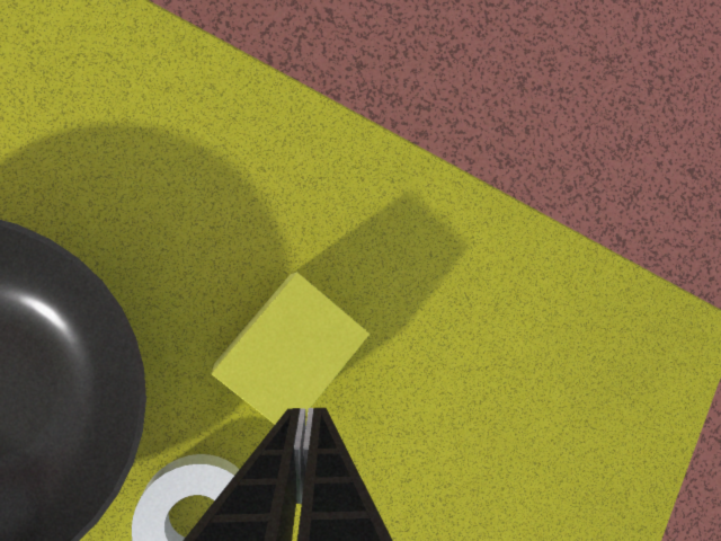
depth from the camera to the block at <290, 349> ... 11.7 inches
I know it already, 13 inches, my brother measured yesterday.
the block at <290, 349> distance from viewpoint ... 13 inches
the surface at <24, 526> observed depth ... 12.5 inches
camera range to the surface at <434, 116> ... 49.4 inches
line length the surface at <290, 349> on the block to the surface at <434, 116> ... 40.3 inches
